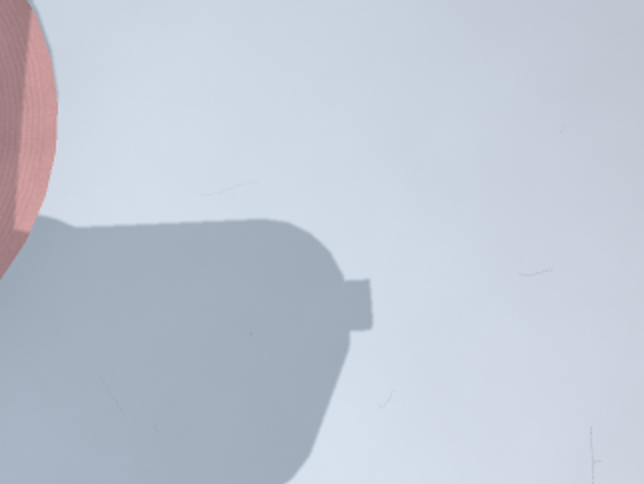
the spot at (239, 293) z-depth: 23 cm
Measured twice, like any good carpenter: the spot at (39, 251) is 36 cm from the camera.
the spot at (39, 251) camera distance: 36 cm
